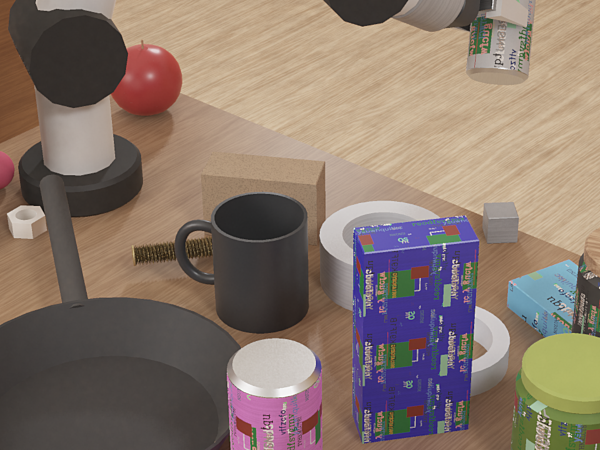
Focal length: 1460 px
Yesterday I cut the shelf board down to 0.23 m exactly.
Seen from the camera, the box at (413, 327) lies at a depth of 1.077 m.
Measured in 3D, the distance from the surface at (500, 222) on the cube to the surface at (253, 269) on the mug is 0.267 m.
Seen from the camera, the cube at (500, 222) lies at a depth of 1.356 m.
